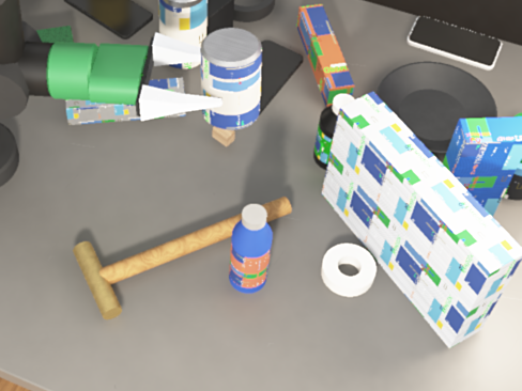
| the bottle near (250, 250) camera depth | 1117 millimeters. |
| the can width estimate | 71 millimeters. |
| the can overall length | 126 millimeters. |
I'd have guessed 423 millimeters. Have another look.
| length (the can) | 126 millimeters. |
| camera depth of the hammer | 1210 millimeters. |
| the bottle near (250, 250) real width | 48 millimeters. |
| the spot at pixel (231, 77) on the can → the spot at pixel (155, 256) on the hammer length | 278 millimeters. |
